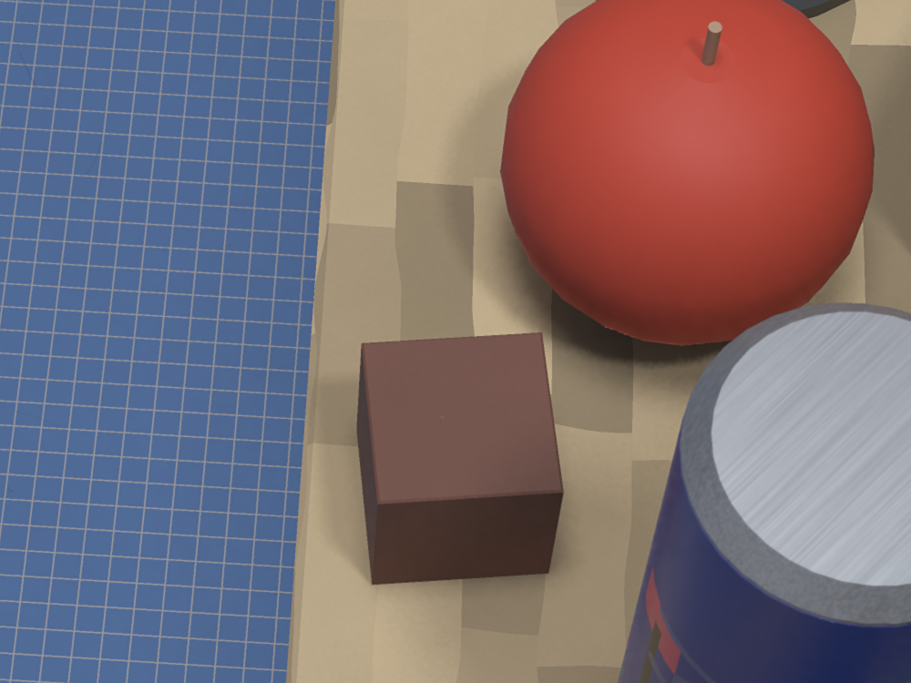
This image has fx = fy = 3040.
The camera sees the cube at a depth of 0.549 metres.
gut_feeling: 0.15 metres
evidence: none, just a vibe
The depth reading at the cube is 0.549 metres.
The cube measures 0.038 metres across.
